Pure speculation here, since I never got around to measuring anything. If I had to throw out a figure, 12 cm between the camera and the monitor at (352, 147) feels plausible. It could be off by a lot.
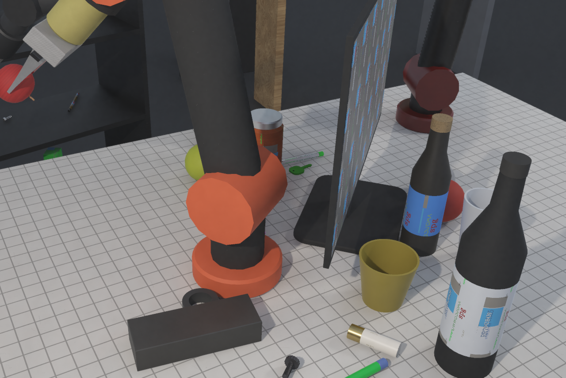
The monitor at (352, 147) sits 88.6 cm from the camera.
